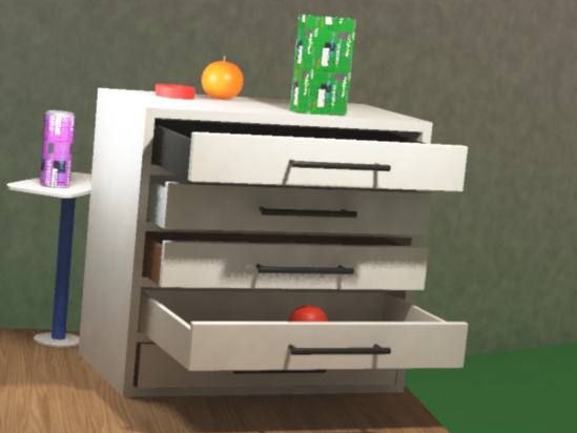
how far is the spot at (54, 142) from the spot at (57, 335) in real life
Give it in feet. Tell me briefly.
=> Somewhere around 1.2 ft.
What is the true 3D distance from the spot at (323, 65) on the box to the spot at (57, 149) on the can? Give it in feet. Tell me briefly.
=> About 1.6 ft, straight-line.
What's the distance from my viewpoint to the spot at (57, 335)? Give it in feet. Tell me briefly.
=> It's about 9.8 ft away.
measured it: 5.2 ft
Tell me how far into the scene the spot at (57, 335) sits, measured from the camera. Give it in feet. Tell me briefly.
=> Using the given value, 5.2 ft.
